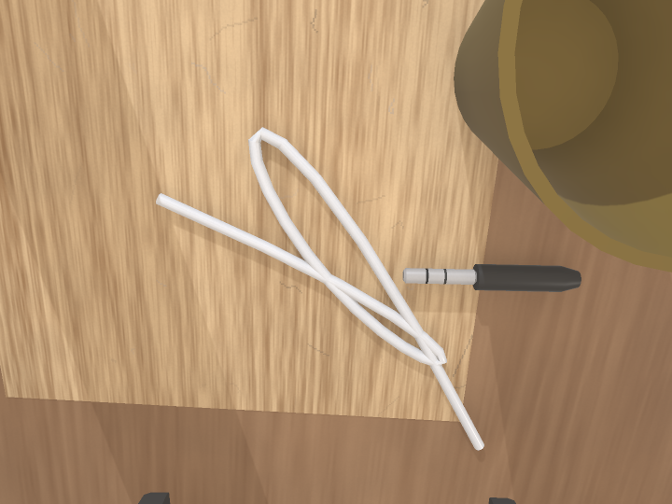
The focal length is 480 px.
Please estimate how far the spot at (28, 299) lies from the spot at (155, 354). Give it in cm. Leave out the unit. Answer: 6
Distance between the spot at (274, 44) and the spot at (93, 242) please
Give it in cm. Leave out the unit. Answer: 11.2
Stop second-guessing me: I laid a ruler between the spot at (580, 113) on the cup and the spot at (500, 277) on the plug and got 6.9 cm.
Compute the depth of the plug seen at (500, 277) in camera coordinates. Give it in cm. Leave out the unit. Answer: 19.5
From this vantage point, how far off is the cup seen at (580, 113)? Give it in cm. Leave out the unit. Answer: 18.2
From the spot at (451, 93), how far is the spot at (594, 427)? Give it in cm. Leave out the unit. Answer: 16.8
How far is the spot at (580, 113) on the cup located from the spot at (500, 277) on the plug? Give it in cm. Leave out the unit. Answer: 6.9
